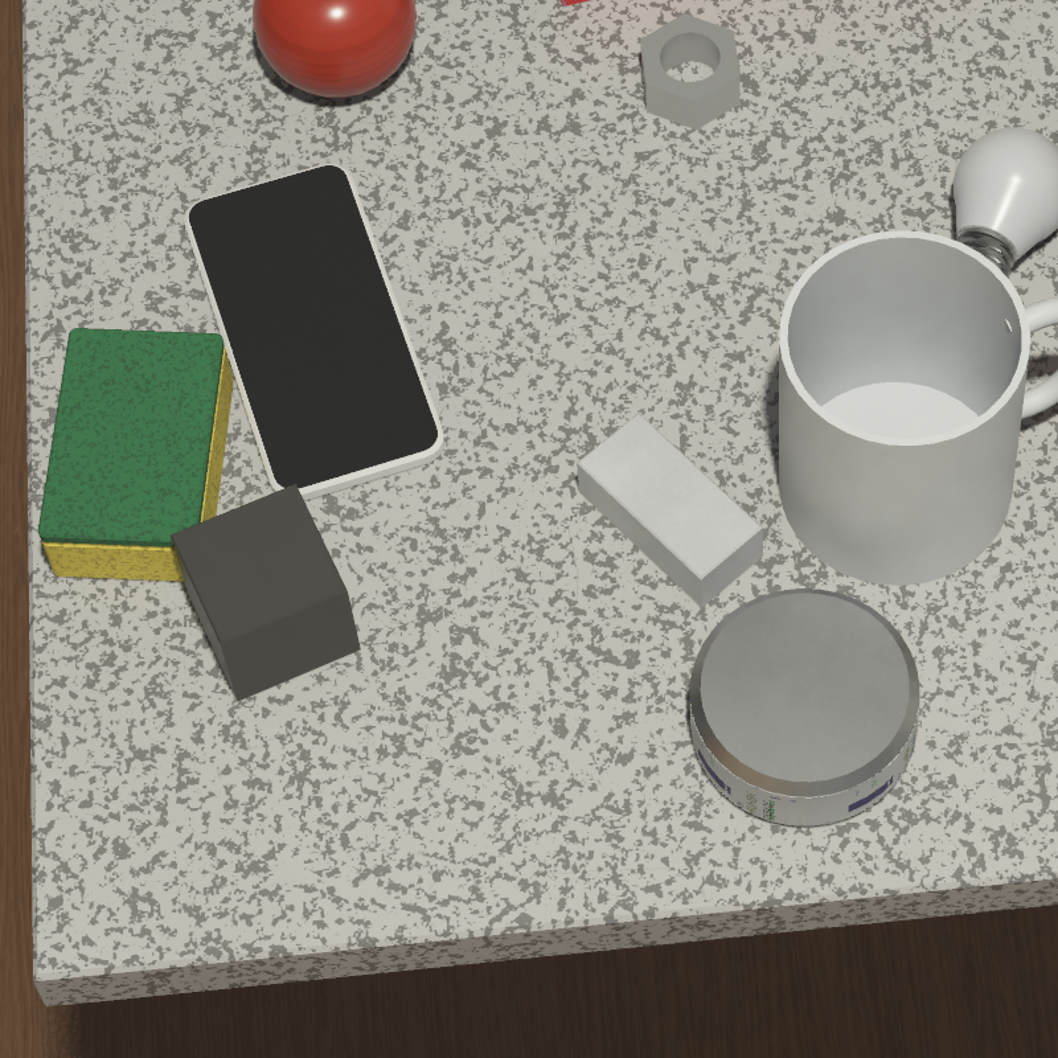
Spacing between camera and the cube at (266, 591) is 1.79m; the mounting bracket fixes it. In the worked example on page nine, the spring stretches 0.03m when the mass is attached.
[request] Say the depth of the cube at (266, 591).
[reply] 1.79m
